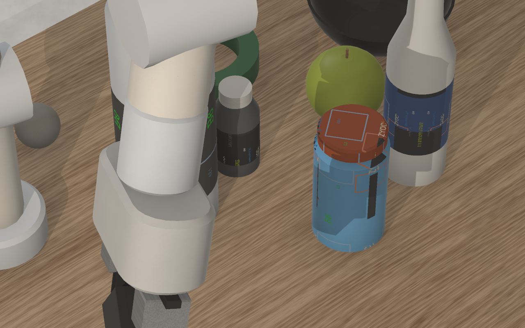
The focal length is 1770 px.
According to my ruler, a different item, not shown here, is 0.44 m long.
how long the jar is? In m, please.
0.13 m
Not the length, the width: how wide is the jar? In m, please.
0.06 m
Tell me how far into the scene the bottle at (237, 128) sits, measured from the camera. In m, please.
1.58 m
